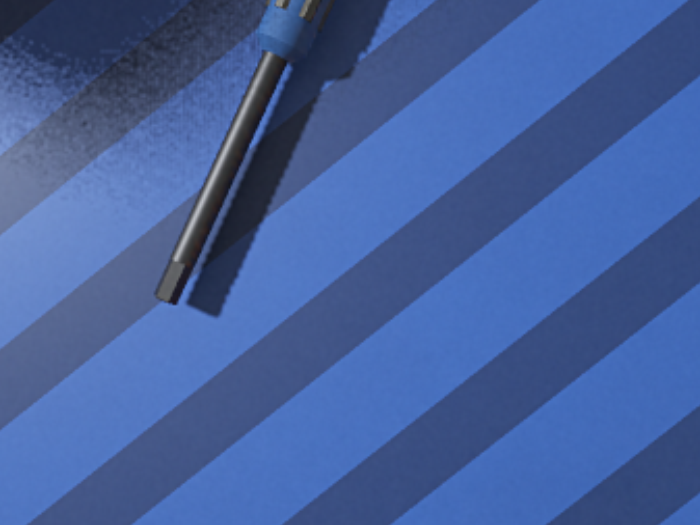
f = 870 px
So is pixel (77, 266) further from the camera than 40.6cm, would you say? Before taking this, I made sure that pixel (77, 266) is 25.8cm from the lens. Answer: No
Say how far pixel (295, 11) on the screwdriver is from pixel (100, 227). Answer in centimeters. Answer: Straight line: 8.6cm.
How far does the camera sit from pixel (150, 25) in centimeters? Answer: The camera is 25.6cm from pixel (150, 25).
